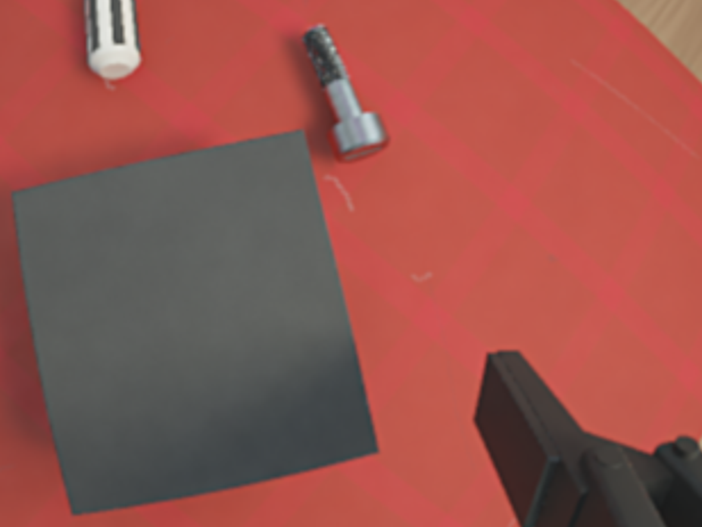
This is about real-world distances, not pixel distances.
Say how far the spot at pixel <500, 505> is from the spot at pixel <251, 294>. around 120 millimeters
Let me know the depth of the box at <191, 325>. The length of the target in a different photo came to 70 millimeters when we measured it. around 128 millimeters
